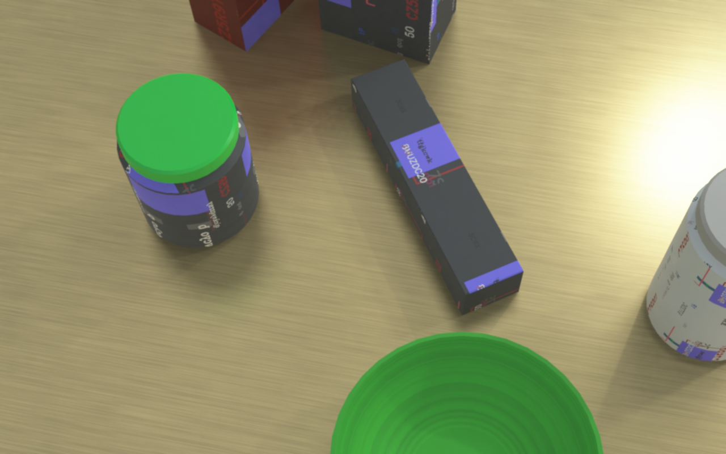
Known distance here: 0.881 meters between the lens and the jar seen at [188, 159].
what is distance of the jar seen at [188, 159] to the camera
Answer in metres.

0.881 meters.

